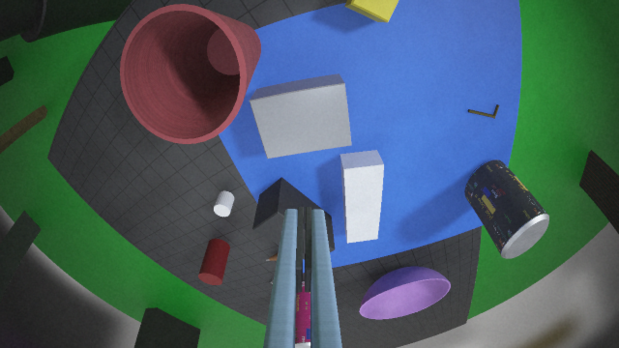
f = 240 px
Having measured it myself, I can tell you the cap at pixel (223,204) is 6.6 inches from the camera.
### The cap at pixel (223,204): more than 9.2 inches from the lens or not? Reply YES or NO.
NO.

